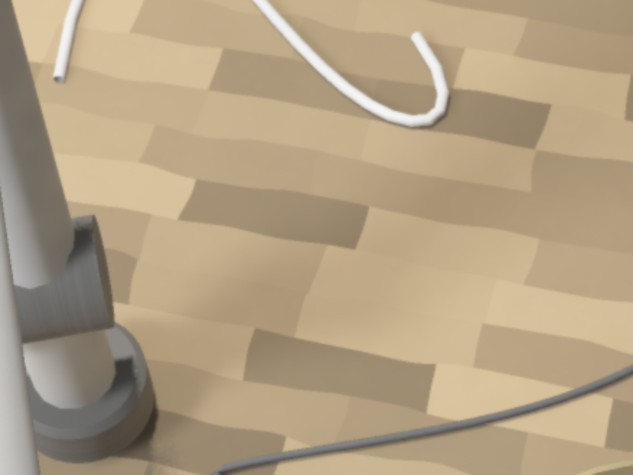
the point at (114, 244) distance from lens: 1282 mm
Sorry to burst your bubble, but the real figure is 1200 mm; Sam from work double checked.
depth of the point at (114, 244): 1200 mm
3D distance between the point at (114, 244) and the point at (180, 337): 66 mm
